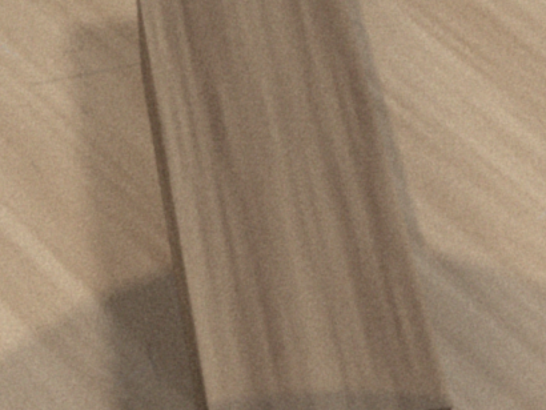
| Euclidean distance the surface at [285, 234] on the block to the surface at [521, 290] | 6 centimetres. |
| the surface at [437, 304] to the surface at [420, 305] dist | 4 centimetres. |
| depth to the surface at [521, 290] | 32 centimetres. |
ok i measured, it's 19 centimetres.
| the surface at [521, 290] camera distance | 19 centimetres. |
